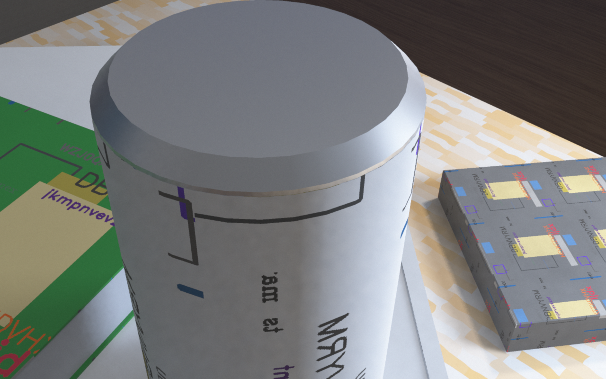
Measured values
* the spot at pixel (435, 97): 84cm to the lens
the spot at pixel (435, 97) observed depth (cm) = 84
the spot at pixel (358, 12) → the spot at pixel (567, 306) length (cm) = 269.2
